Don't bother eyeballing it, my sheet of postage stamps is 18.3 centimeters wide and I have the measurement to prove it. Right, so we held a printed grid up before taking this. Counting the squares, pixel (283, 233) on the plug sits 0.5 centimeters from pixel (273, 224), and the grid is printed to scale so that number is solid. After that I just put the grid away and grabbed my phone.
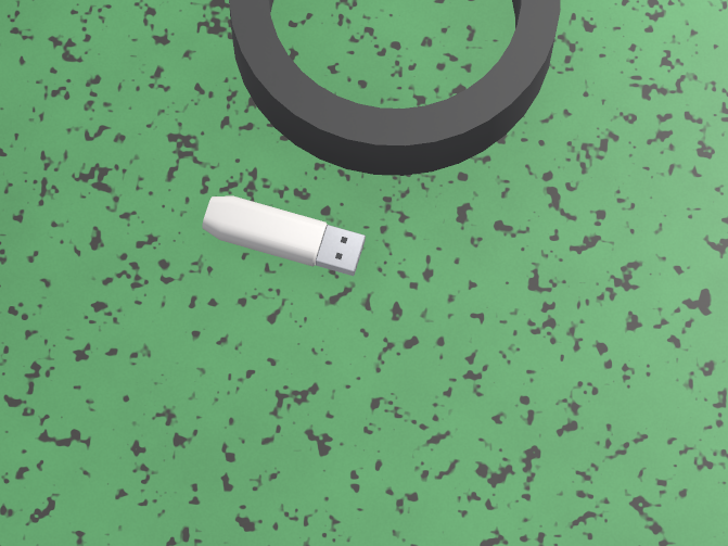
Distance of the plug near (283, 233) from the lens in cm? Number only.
88.1
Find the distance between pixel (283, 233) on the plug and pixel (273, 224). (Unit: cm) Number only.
0.5
